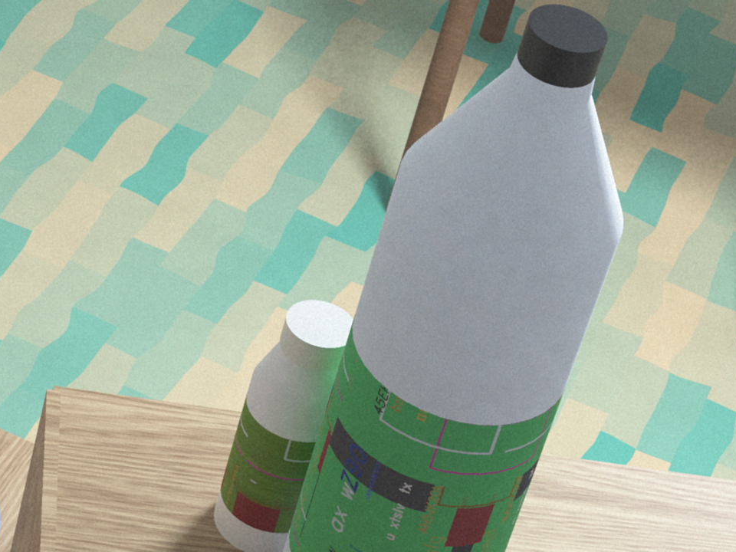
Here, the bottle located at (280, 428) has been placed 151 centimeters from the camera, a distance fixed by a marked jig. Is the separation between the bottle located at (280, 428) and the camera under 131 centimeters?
no
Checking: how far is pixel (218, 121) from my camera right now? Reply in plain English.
Pixel (218, 121) is at a depth of 375.4 centimeters.
